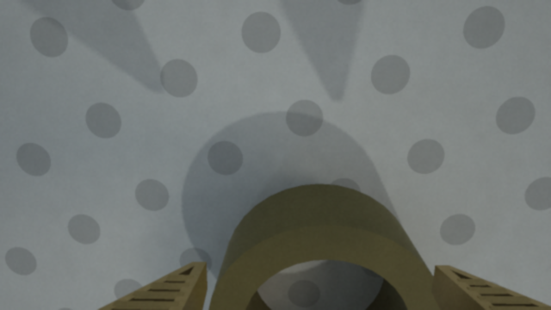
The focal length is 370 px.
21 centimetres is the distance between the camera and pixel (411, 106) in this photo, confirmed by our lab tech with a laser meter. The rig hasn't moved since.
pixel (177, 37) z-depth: 20 centimetres.
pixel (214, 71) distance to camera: 21 centimetres.
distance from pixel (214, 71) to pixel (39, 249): 17 centimetres.
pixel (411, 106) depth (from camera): 21 centimetres.
